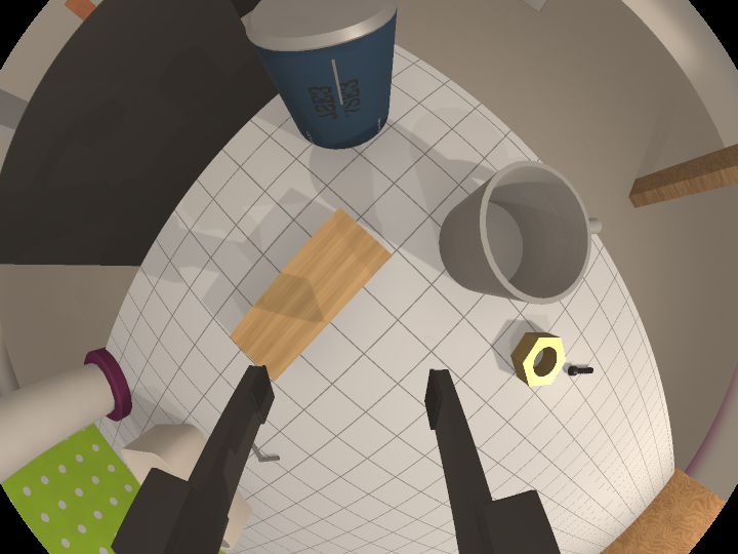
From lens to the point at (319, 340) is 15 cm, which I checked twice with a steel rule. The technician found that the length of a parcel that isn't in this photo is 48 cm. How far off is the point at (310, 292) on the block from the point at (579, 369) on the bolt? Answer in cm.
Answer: 19 cm
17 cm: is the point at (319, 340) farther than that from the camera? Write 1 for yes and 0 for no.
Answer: 0
